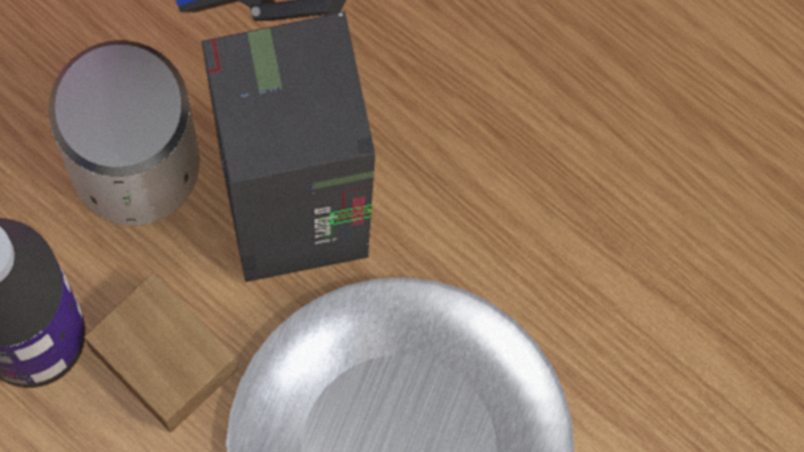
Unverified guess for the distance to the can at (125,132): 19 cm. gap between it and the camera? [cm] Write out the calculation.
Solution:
Physical size ≈ 7.1 cm
Edge pixels: (61, 154), (191, 111)
Size in the image = √((191 − 61)² + (154 − 111)²) = 137 px
Focal length ≈ 2340 px
Depth = focal length × physical size / size in the image = 2340 × 7.1 / 137 = 121.3 cm
